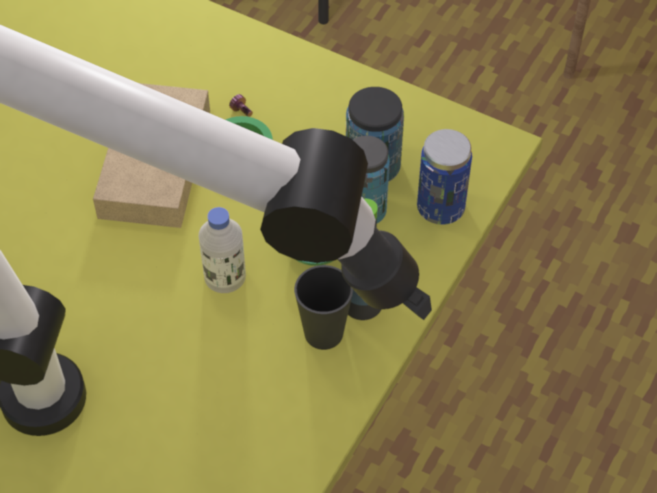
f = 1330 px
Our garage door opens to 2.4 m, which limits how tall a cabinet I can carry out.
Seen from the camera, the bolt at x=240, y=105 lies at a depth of 2.1 m.
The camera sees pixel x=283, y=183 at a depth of 1.3 m.
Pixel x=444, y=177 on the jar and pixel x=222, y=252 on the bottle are 0.3 m apart.
